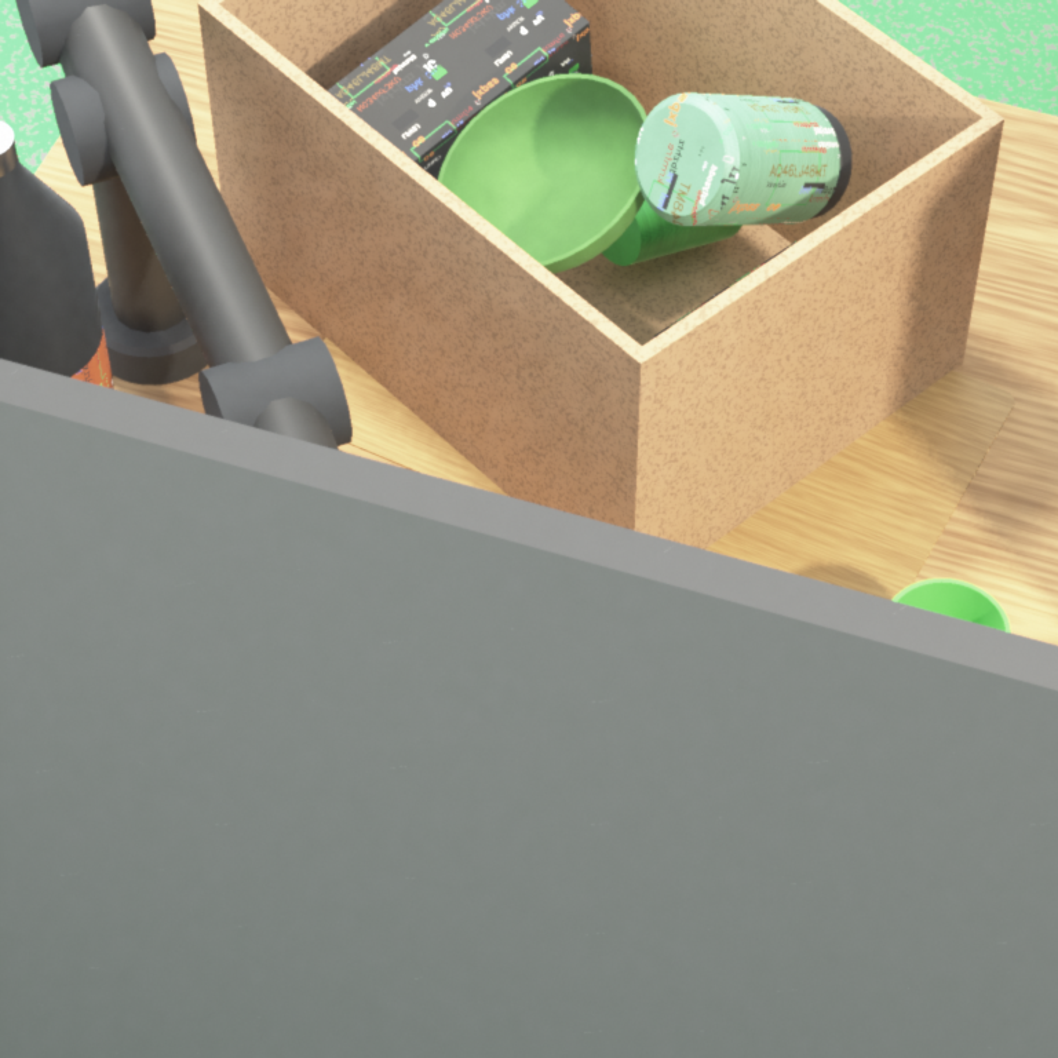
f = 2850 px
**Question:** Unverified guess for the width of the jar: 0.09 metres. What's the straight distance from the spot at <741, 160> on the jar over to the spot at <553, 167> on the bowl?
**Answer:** My estimate is 0.18 metres.

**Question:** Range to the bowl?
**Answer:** Around 1.78 metres.

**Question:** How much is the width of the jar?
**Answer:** I'd put it at 0.07 metres.

